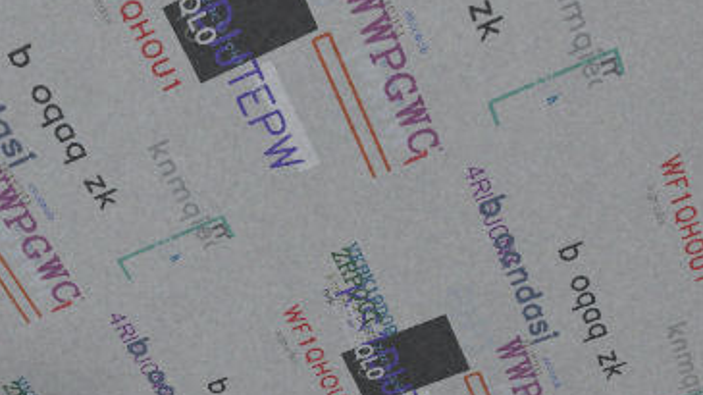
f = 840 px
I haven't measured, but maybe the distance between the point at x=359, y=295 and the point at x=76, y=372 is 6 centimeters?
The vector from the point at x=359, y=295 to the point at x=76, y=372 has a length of 5 centimeters.
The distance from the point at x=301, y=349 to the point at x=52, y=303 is 5 centimeters.
